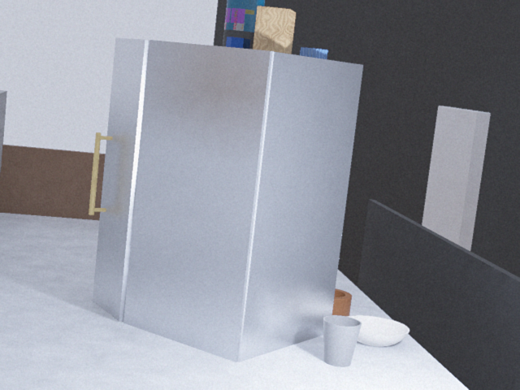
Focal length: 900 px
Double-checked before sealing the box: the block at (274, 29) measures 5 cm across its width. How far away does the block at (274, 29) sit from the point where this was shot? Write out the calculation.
Real size ≈ 5.0 cm (as stated)
Edge pixels: (255, 27), (293, 32)
Size in pixels = √((293 − 255)² + (32 − 27)²) = 38 px
Depth = focal length × real size ÷ size in pixels = 900 × 5.0 ÷ 38 = 118.4 cm
